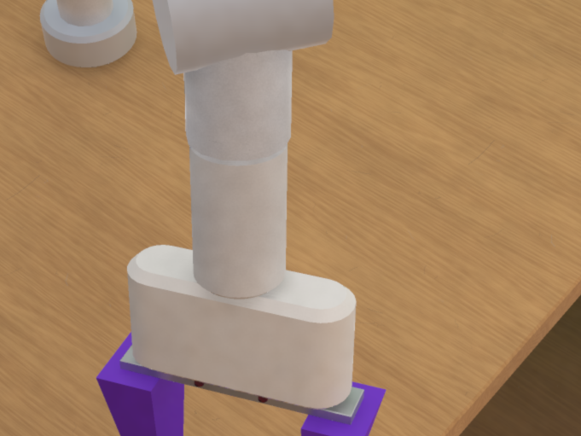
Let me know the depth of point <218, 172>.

Around 56.1 centimetres.

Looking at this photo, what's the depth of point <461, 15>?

I'd say 113.6 centimetres.

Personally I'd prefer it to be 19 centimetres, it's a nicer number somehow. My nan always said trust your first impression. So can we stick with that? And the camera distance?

About 113.6 centimetres.

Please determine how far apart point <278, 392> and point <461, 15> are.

Just about 59.9 centimetres.

